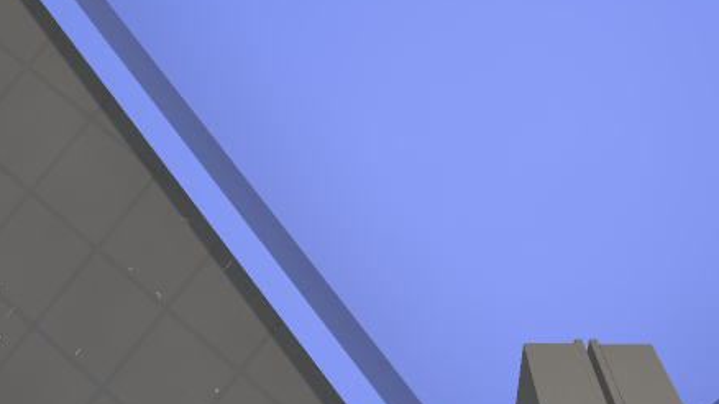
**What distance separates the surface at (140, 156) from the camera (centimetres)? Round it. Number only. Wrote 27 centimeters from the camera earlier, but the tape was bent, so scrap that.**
24

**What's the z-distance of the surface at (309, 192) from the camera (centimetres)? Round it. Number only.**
23

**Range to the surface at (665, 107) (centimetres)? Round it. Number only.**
22

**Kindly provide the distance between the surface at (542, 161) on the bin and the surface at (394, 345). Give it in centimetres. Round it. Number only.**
8

